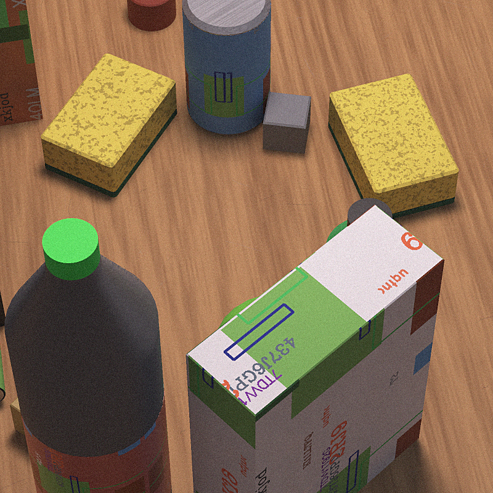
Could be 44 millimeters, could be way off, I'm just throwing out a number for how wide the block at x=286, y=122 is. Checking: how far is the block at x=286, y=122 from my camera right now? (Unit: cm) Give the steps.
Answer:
Actual span ~ 3.4 cm
Opposite edges: (264, 120), (308, 125)
Span in pixels = sqrt((308 - 264)**2 + (125 - 120)**2) = 44 px
Focal length ~ 1800 px
Distance = focal length * actual span / span in pixels = 1800 * 3.4 / 44 = 139.1 cm
